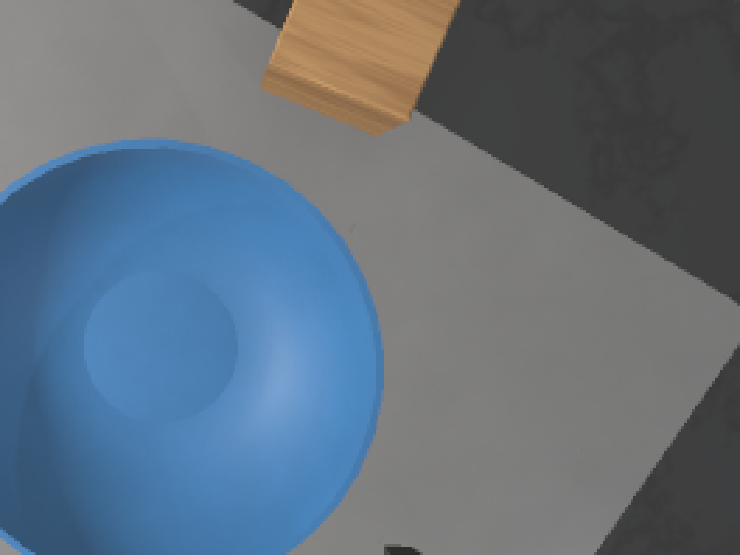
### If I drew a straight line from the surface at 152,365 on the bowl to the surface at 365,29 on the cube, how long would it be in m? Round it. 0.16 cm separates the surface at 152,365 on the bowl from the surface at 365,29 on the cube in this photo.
I think there's been a mix-up: it looks like 0.16 metres, not 0.16 cm.

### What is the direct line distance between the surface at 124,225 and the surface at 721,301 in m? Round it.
Roughly 0.27 metres.

